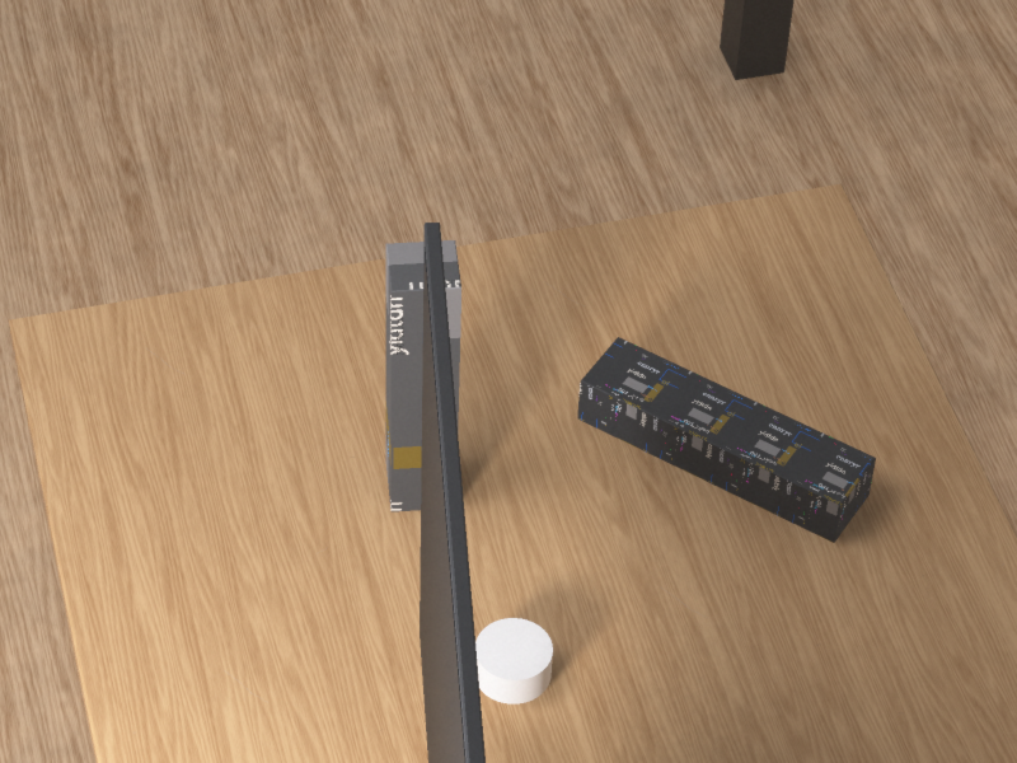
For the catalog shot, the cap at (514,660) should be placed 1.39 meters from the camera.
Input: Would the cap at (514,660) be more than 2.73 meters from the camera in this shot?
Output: nope
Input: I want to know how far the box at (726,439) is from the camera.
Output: approx. 1.87 meters
